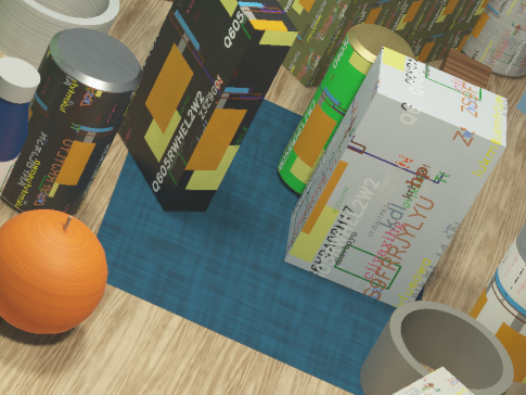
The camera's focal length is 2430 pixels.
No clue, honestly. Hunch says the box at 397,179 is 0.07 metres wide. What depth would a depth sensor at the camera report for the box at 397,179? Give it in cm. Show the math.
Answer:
Real size ≈ 10.7 cm
Endpoints: (330, 144), (463, 217)
Size in pixels = √((463 − 330)² + (217 − 144)²) = 152 px
Depth = focal length × real size ÷ size in pixels = 2430 × 10.7 ÷ 152 = 171.1 cm
